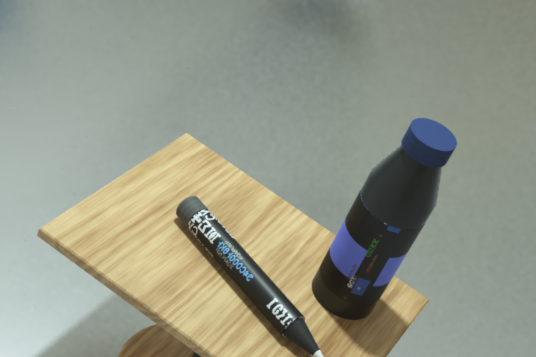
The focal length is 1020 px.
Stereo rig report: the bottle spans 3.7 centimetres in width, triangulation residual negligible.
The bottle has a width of 3.7 centimetres.
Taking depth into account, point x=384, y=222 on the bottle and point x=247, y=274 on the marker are 7.9 centimetres apart.
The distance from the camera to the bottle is 51.8 centimetres.
